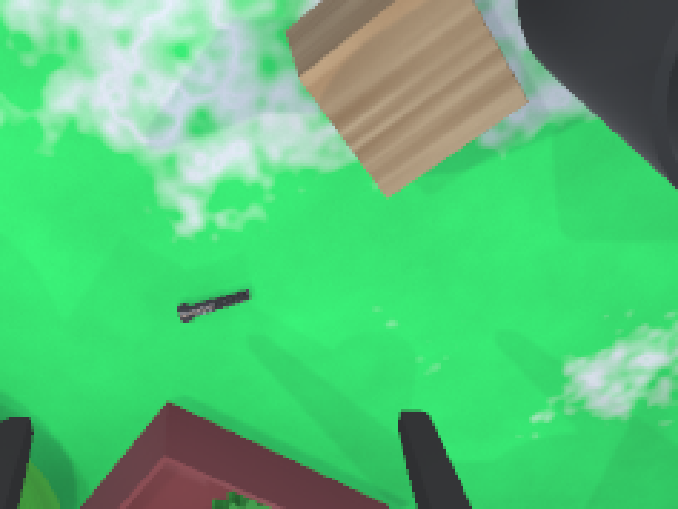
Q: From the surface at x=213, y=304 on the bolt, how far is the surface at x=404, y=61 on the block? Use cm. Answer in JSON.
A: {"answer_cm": 12}
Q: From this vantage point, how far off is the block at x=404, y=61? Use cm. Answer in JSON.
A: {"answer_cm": 20.6}
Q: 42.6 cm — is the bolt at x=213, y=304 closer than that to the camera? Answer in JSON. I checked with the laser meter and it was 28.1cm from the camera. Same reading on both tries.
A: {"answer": true}
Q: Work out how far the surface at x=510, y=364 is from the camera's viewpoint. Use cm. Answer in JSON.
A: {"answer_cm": 32.4}
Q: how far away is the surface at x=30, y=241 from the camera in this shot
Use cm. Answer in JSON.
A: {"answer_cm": 26.2}
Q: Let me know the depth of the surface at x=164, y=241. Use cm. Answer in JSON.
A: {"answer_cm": 27.1}
